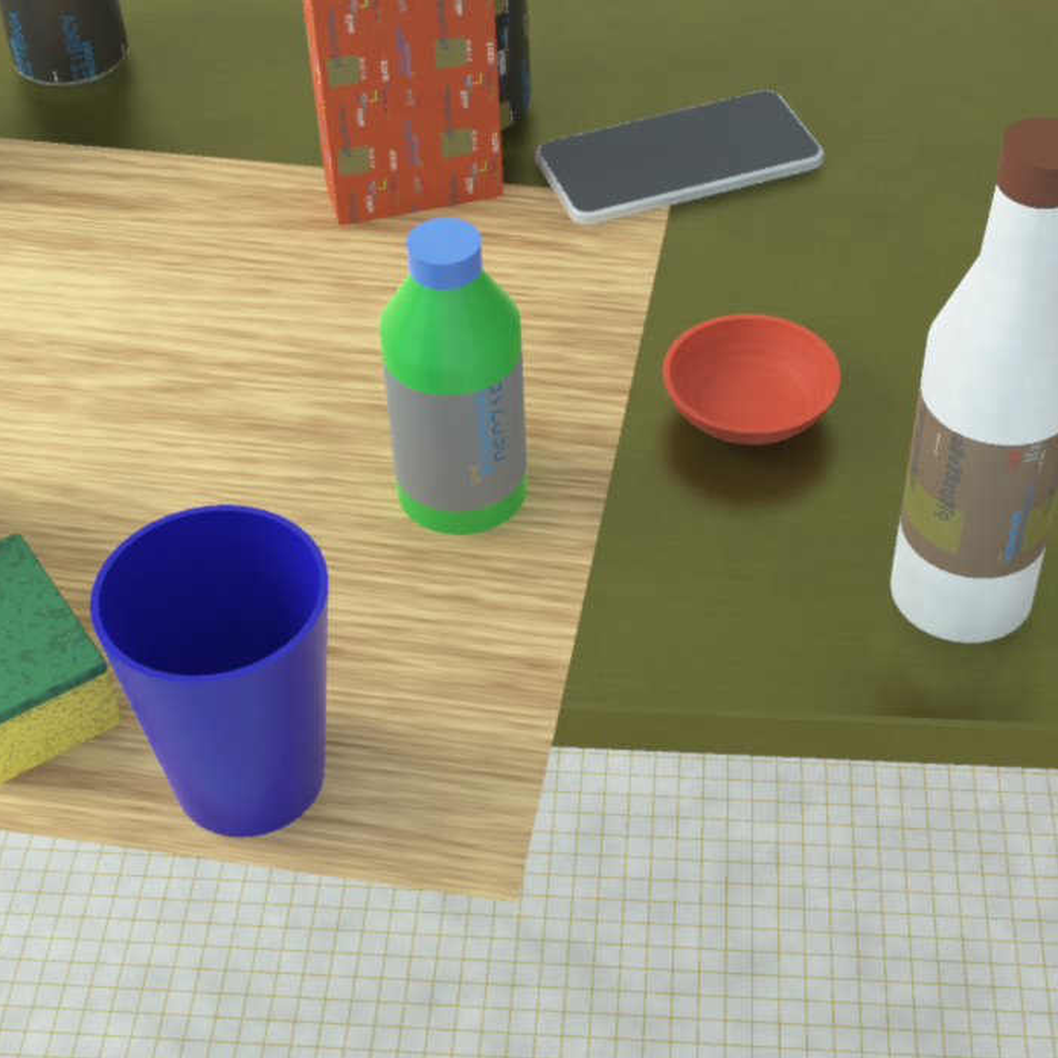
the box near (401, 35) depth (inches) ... 37.9
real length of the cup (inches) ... 5
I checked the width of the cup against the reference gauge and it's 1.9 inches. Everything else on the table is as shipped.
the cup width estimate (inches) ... 1.9
